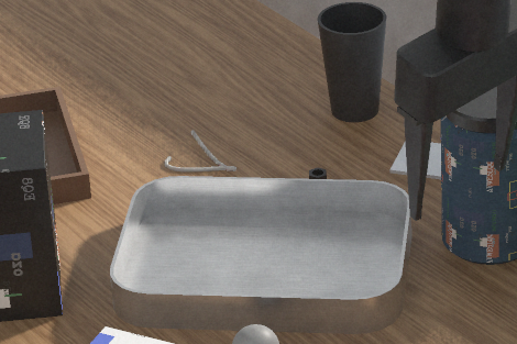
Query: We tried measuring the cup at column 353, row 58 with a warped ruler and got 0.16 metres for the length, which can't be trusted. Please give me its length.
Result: Somewhere around 0.11 metres.
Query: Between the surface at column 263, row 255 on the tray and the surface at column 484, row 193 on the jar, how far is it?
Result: The distance is about 0.21 metres.
